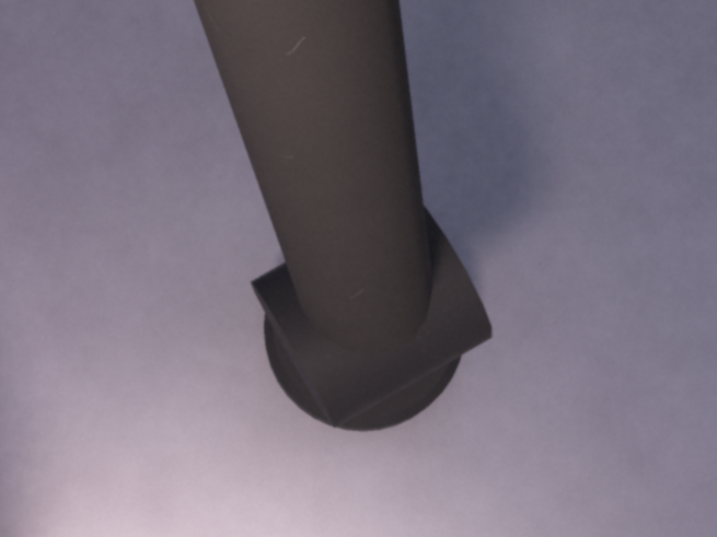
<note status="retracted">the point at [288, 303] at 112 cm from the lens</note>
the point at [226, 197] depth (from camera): 82 cm
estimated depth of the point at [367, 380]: 69 cm
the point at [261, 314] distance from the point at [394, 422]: 8 cm
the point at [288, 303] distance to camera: 68 cm
